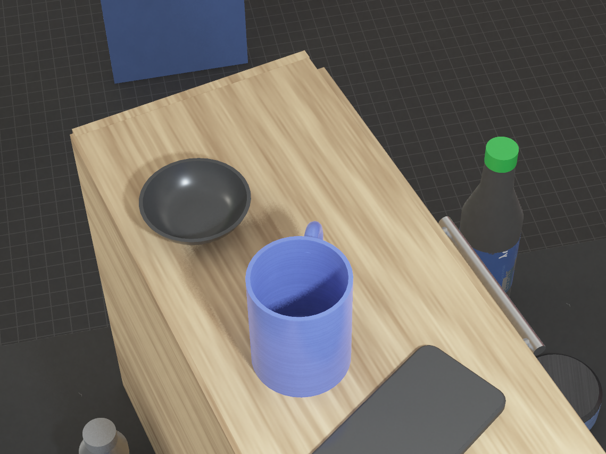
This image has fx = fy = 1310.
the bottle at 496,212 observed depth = 124.4 cm
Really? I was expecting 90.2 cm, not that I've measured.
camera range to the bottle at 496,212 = 124.4 cm
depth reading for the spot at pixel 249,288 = 83.3 cm
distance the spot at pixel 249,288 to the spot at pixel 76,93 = 219.3 cm
